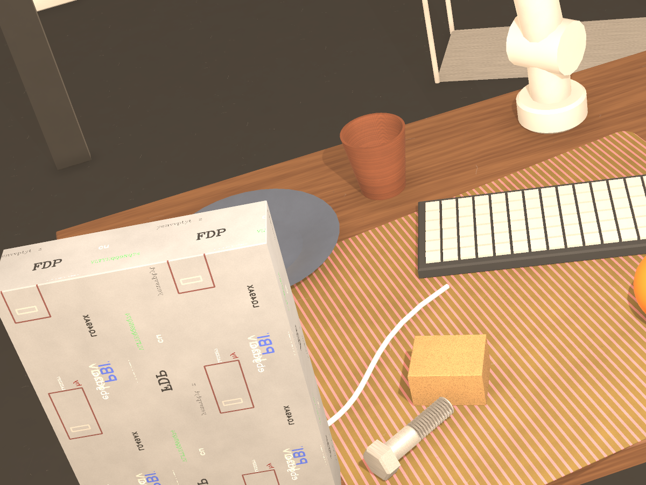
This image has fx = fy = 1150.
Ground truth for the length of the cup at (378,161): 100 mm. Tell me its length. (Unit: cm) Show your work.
Real size: about 10.0 cm (as stated)
Answer: 10.0 cm
